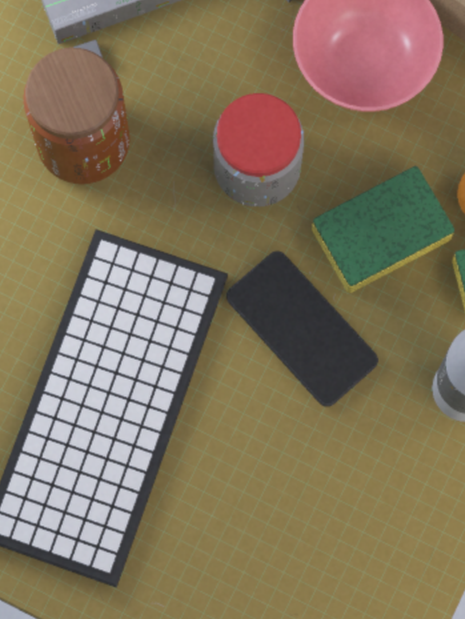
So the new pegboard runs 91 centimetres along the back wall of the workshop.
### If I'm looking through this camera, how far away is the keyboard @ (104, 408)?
About 179 centimetres

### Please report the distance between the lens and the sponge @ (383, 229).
About 181 centimetres

